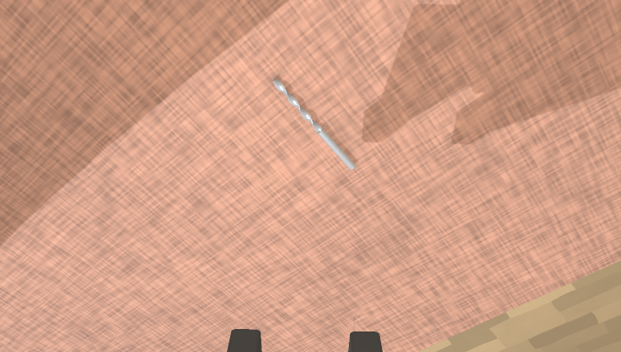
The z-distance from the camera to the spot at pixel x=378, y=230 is 20cm.
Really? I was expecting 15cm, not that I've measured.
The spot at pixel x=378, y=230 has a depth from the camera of 20cm.
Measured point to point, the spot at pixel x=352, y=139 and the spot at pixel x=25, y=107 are 15cm apart.
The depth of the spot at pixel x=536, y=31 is 16cm.
